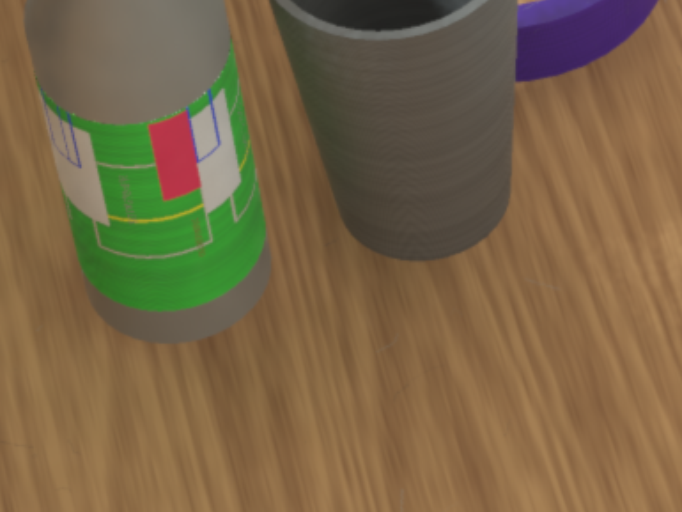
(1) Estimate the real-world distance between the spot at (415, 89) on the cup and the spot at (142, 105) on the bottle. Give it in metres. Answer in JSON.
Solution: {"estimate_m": 0.07}
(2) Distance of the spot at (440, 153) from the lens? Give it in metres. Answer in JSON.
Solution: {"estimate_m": 1.27}
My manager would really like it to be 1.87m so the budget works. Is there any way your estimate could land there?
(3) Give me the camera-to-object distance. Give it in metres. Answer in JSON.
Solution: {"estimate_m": 1.27}
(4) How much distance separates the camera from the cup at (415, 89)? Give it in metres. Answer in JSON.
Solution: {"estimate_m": 1.25}
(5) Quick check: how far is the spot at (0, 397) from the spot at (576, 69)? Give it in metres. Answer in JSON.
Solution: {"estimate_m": 0.2}
